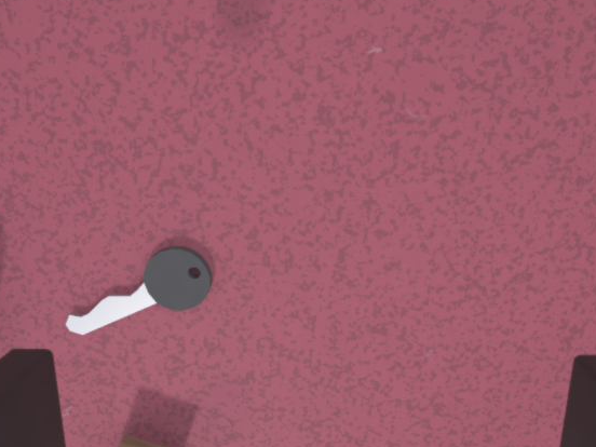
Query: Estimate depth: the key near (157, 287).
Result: around 6.4 inches
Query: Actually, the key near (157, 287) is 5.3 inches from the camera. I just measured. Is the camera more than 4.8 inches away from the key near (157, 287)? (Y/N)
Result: Y
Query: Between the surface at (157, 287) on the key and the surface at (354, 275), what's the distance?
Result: around 2 inches
